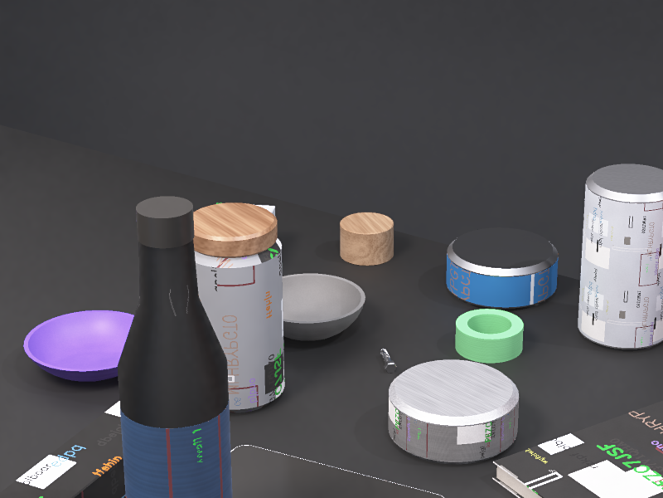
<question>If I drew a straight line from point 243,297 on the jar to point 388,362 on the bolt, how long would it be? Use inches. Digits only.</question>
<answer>5.5</answer>
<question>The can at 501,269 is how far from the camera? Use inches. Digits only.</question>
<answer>51.7</answer>
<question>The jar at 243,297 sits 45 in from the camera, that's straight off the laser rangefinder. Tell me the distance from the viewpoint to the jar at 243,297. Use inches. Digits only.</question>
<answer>45</answer>
